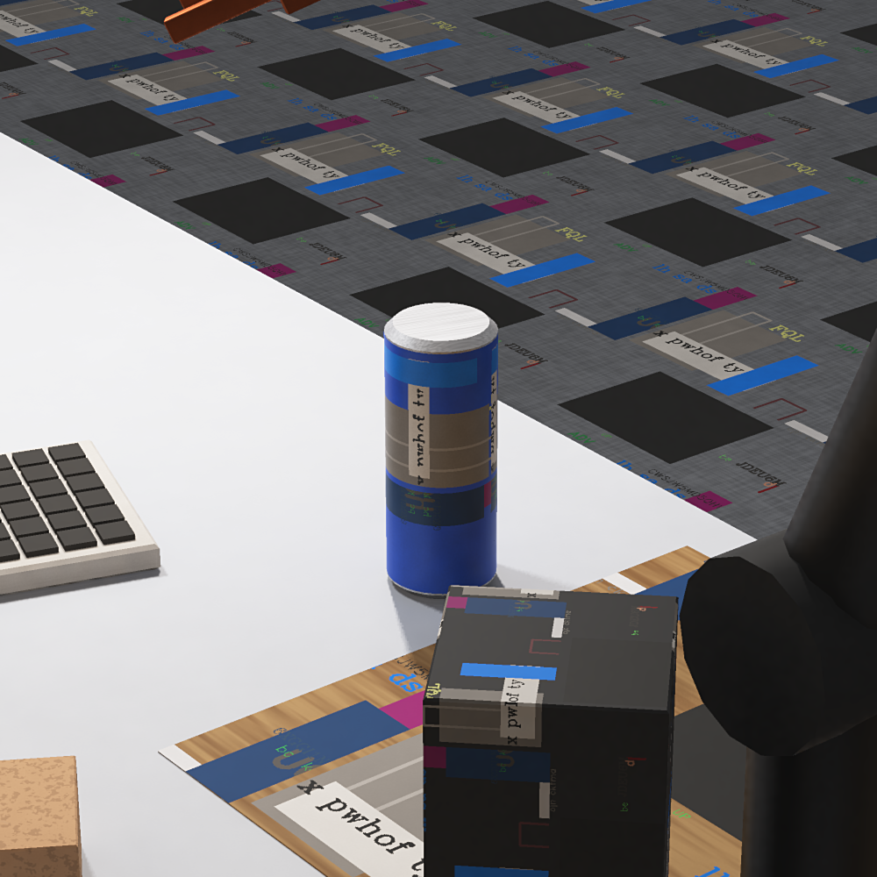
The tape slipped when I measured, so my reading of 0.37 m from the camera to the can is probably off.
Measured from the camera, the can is 1.38 m away.
